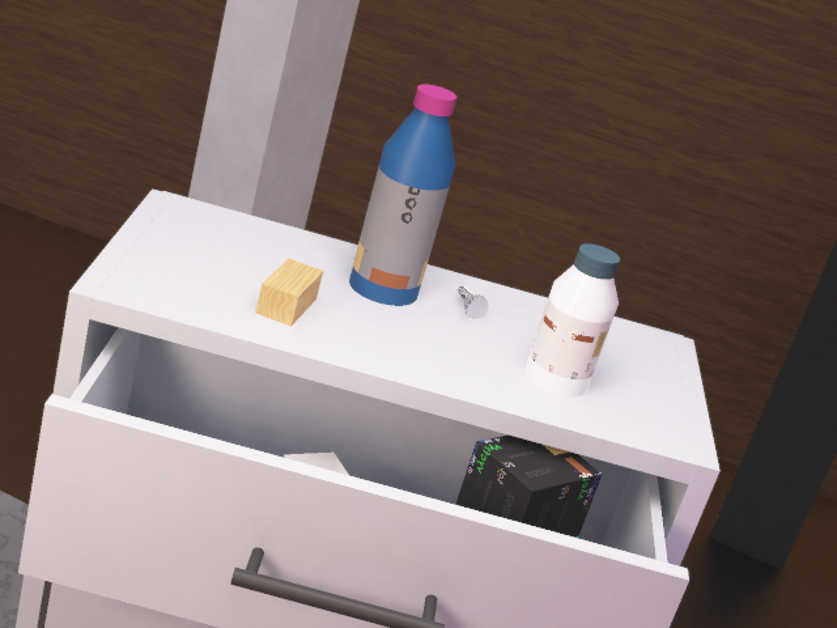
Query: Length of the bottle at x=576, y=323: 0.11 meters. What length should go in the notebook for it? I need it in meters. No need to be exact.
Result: 0.11 meters.
